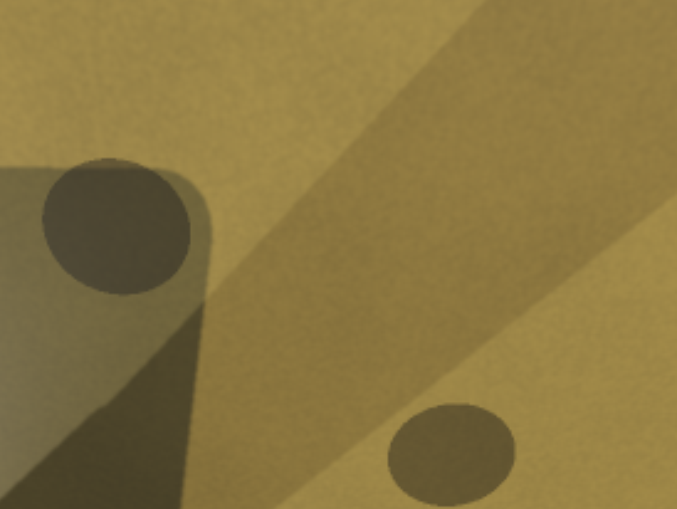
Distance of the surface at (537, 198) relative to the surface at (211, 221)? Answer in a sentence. The distance from the surface at (211, 221) to the surface at (537, 198) is 29 millimeters.
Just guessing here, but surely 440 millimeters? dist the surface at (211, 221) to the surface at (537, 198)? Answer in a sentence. From the surface at (211, 221) to the surface at (537, 198) it is 29 millimeters.
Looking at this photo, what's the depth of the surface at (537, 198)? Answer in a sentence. The range from the camera to the surface at (537, 198) is 75 millimeters.
